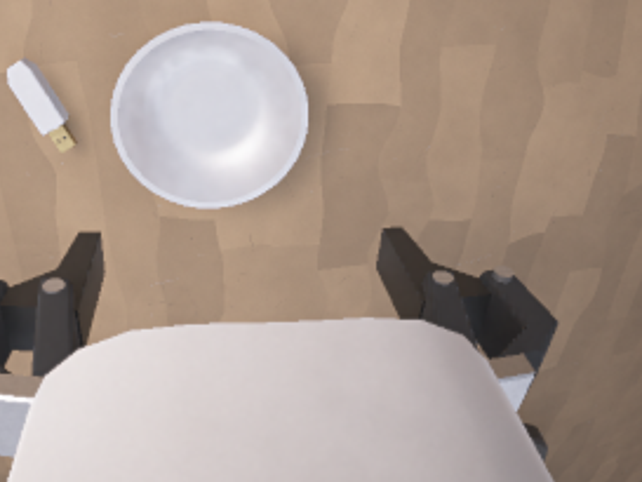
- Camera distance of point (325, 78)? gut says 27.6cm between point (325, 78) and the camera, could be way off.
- 24.7cm
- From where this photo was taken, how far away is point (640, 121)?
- 30.1cm
